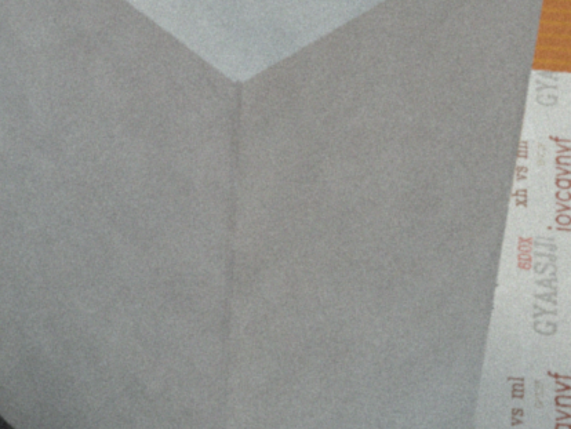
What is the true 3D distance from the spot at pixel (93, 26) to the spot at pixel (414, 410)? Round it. 0.5 metres
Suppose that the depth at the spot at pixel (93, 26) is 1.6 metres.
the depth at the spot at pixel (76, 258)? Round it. 1.8 metres
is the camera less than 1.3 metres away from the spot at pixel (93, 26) no
